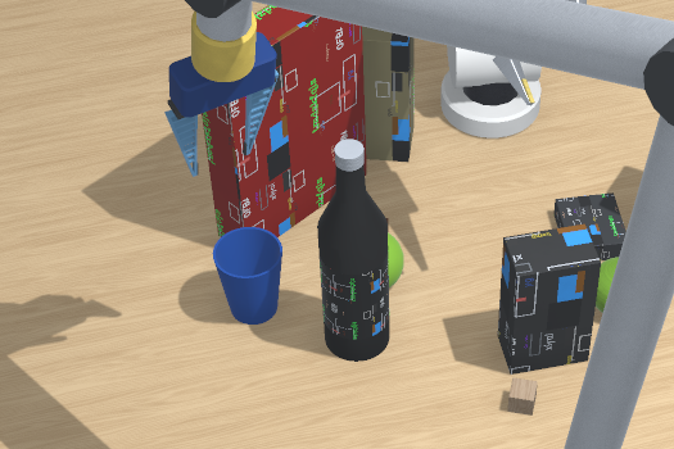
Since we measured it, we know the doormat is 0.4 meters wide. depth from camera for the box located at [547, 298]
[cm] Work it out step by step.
Physical span ≈ 10.6 cm
Endpoints: (499, 296), (594, 302)
Apparent span = √((594 − 499)² + (302 − 296)²) = 95 px
Focal length ≈ 1590 px
Distance from the camera = focal length × physical span / apparent span = 1590 × 10.6 / 95 = 177.4 cm
